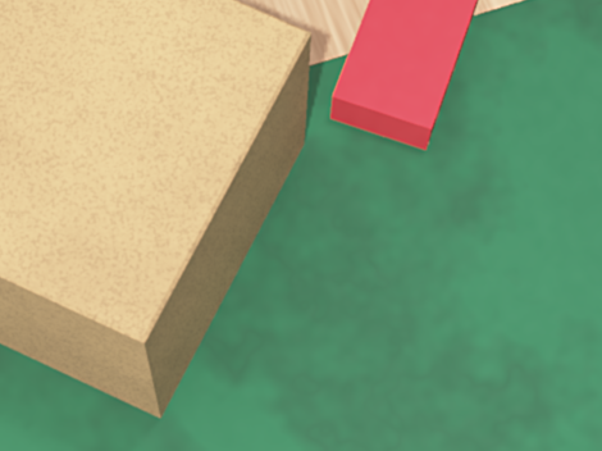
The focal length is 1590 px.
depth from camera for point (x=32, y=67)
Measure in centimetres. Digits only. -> 33.9
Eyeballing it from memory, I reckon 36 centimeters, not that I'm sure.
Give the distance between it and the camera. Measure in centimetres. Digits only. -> 33.9
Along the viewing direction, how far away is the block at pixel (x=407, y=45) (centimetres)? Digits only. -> 39.7
